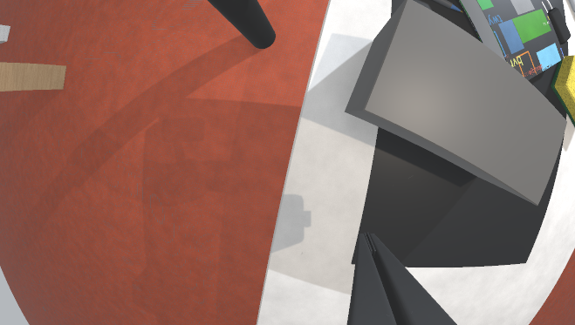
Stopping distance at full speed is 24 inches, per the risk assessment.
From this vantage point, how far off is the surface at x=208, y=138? ~35 inches
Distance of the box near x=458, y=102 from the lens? ~5 inches
